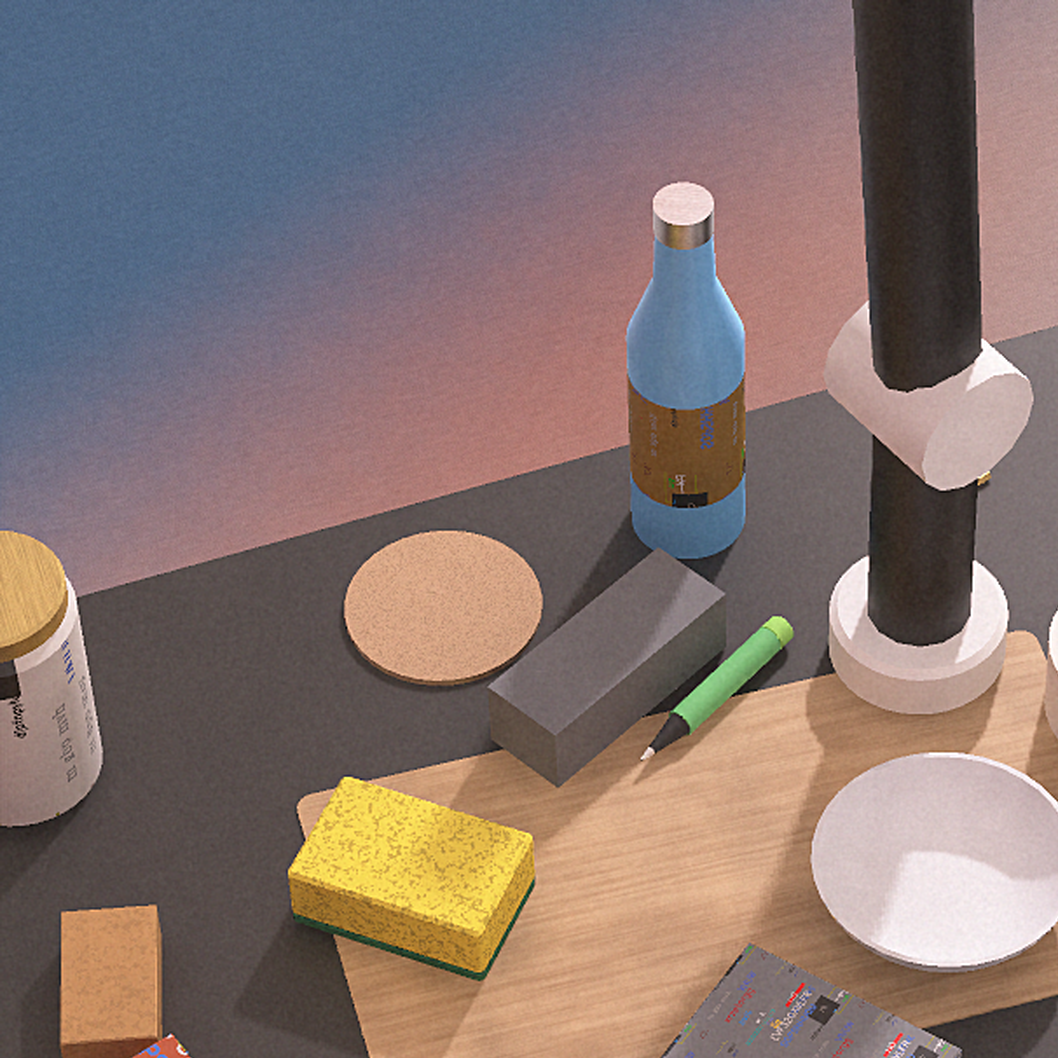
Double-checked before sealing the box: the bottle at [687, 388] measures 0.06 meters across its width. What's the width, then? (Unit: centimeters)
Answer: 6 cm
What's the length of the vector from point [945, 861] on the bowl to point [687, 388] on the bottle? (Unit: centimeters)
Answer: roughly 28 cm
